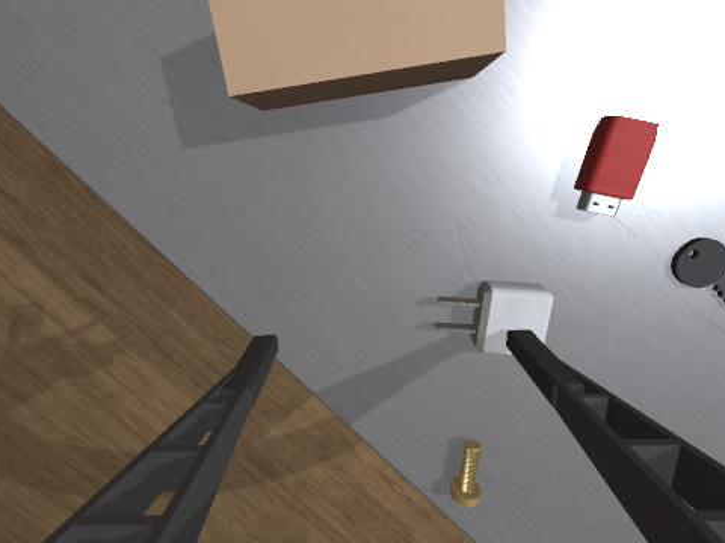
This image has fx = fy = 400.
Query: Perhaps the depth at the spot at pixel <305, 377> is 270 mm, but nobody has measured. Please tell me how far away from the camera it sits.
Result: 201 mm
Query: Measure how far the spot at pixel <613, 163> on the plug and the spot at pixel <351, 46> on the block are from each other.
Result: 110 mm
